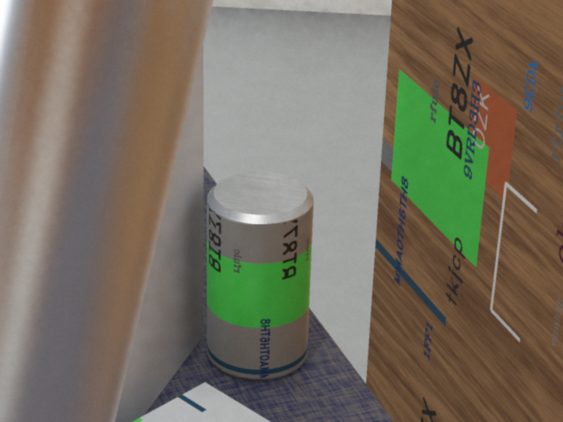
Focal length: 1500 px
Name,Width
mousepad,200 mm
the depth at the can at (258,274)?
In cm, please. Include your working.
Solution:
Real size ~ 13.3 cm
Endpoints: (260, 172), (260, 380)
Size in the image = 380 - 172 = 208 px
Depth = focal length * real size / size in the image = 1500 * 13.3 / 208 = 95.9 cm
